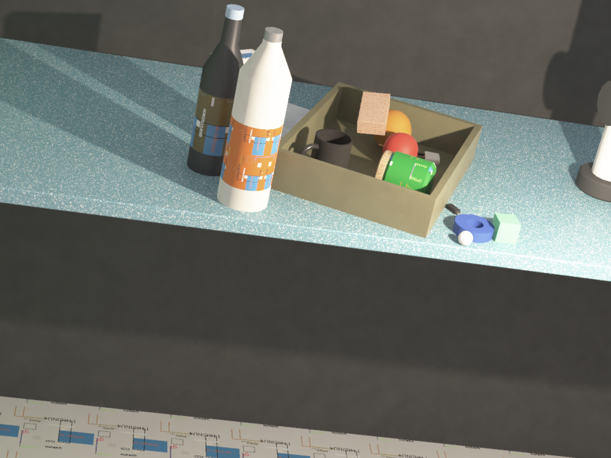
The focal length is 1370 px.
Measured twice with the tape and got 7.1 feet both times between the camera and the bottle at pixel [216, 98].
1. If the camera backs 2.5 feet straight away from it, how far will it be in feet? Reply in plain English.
That comes to 9.6 feet.
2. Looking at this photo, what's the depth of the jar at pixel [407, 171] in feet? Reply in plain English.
Depth: 7.3 feet.
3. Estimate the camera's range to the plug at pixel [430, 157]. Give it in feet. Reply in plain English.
The camera is 8 feet from the plug at pixel [430, 157].
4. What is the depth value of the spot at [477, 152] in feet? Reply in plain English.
8.3 feet.
